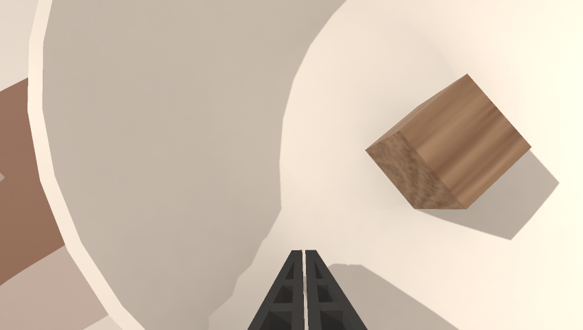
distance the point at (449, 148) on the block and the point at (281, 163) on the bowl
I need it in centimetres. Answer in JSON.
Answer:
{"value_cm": 5.4}
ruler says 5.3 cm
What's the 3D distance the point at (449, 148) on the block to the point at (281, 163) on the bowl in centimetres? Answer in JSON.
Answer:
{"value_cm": 5.3}
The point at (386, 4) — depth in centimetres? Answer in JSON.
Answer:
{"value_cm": 11.7}
